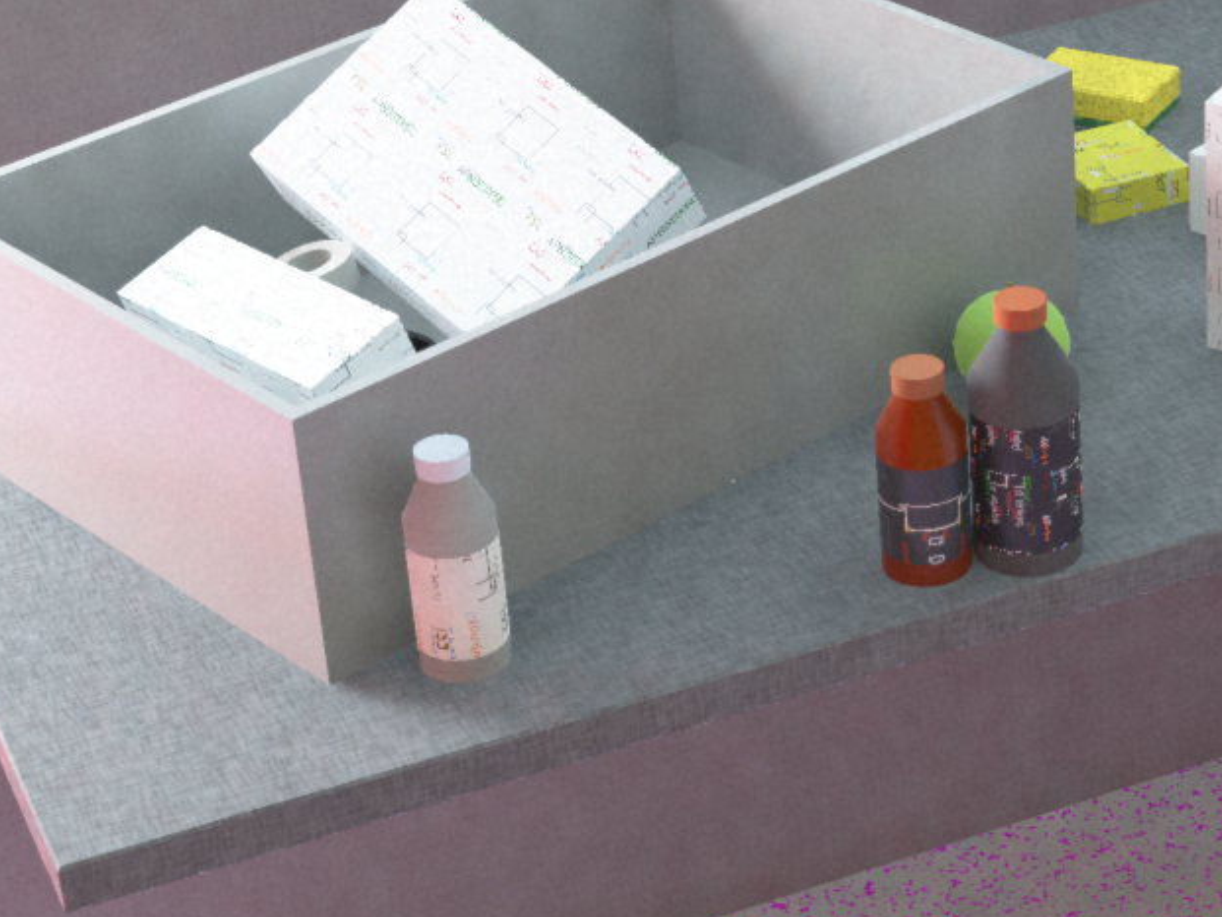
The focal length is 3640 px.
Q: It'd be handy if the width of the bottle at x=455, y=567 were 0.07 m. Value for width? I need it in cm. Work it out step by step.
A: Depth ≈ 199.3 cm
Opposite edges: (407, 564), (501, 552)
Span in pixels = sqrt((501 - 407)^2 + (564 - 552)^2) = 95 px
Real span = depth * span in pixels / focal length = 199.3 * 95 / 3640 = 5.2 cm
